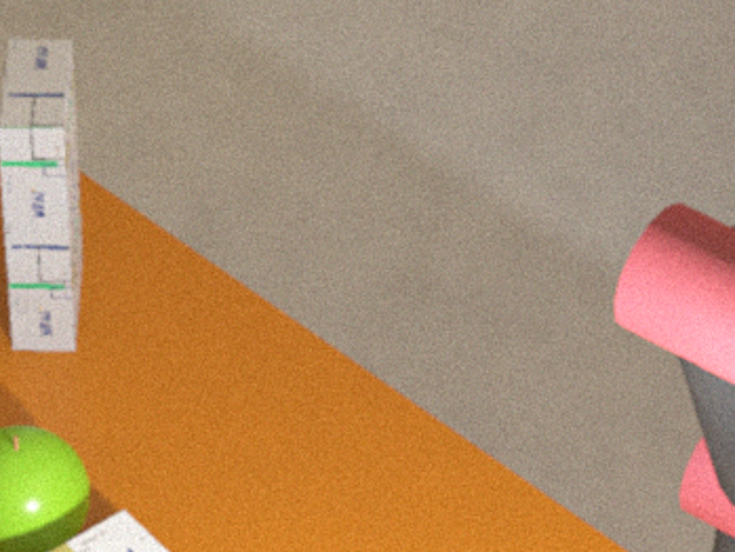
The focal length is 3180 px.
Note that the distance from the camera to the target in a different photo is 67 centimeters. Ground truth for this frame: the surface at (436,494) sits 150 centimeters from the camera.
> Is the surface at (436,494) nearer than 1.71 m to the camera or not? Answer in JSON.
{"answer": true}
